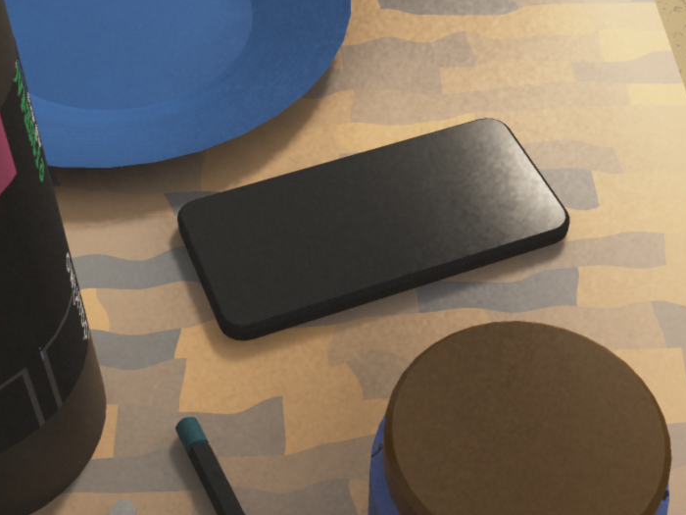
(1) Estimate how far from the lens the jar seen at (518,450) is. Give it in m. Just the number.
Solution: 0.305
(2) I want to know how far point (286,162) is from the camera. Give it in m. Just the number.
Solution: 0.501
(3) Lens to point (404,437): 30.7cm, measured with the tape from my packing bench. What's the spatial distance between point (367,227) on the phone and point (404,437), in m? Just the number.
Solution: 0.17
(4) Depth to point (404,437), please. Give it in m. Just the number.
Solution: 0.307
